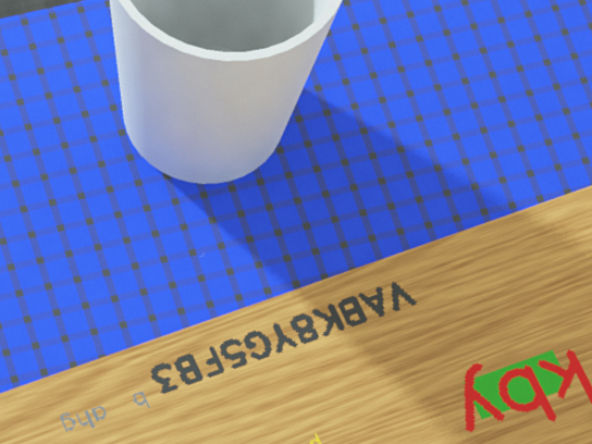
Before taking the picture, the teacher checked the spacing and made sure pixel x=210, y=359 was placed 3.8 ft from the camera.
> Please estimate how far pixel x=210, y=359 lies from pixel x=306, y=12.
Measured point to point, pixel x=210, y=359 and pixel x=306, y=12 are 0.3 ft apart.
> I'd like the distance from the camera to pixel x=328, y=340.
The depth of pixel x=328, y=340 is 3.8 ft.
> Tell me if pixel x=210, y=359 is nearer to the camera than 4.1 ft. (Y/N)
Y
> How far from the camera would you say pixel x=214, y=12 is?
Pixel x=214, y=12 has a depth from the camera of 3.9 ft.
